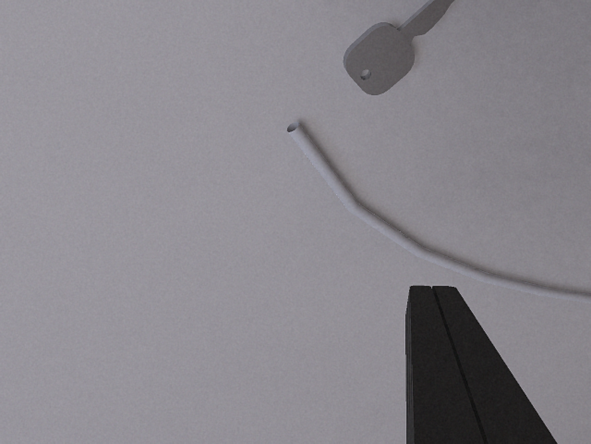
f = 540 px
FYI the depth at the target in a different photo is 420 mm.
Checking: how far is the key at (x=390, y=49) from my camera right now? 190 mm.
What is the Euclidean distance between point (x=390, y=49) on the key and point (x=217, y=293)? 135 mm.
